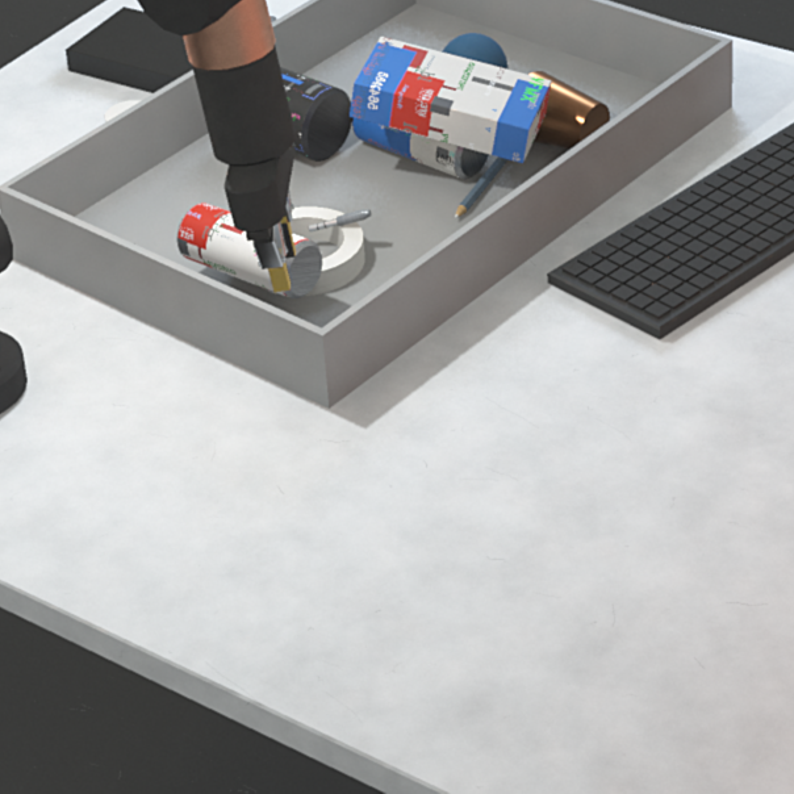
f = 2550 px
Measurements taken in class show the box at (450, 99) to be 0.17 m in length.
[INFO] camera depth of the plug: 2.26 m
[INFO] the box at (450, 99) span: 0.17 m
